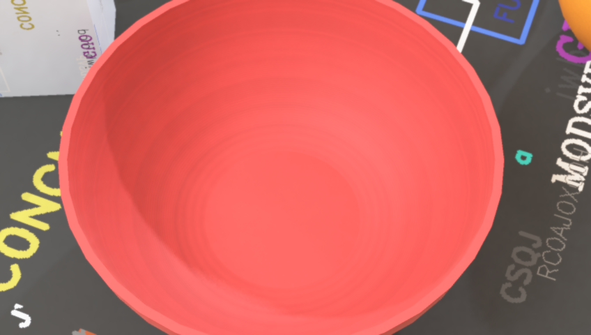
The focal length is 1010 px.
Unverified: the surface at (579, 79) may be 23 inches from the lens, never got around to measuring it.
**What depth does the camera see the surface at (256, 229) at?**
15.4 inches

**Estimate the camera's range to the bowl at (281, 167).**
16 inches

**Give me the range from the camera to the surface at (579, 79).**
17.1 inches

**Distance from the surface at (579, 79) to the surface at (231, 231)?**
6.5 inches

